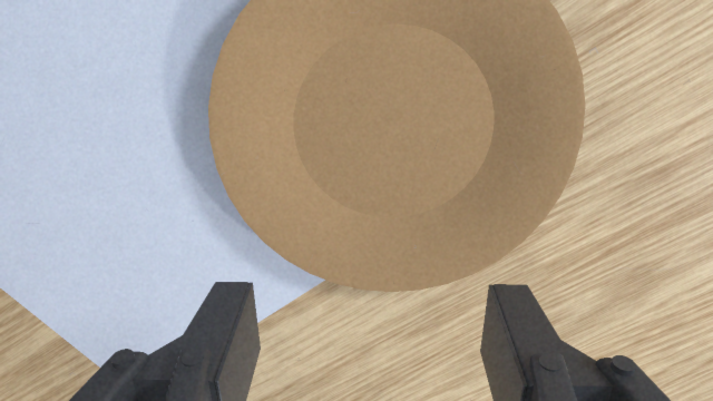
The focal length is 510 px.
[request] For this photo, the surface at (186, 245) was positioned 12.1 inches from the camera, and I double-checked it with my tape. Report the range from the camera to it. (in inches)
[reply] The stated value is 12.1 inches.
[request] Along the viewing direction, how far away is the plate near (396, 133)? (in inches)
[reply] Depth: 10.6 inches.
